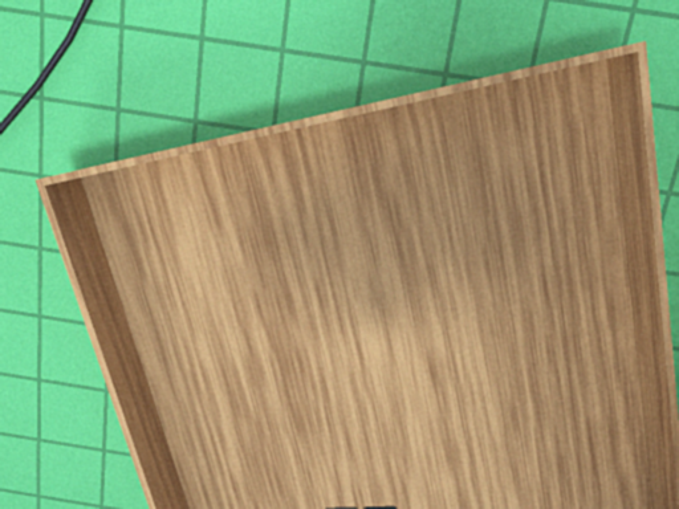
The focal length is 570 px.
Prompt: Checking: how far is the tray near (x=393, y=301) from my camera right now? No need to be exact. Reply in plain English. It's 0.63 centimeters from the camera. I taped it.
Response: 0.63 centimeters can't be right. It looks like about 25 centimeters.

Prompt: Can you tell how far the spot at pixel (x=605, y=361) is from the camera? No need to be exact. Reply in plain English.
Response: 25 centimeters.

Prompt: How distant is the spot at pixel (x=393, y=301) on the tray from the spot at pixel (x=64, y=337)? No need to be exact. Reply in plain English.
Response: The distance is about 16 centimeters.

